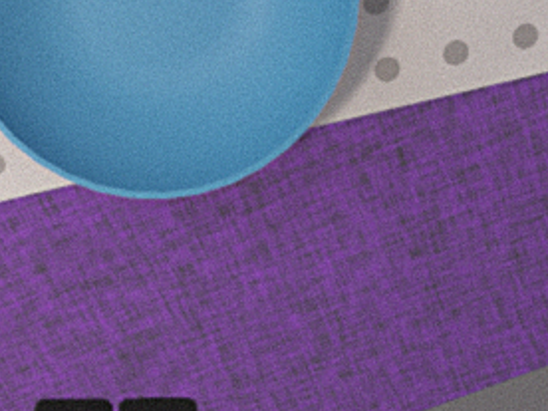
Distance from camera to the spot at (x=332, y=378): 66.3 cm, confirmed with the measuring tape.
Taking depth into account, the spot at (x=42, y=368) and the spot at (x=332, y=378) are 19.6 cm apart.
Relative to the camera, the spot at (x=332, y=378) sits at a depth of 66.3 cm.
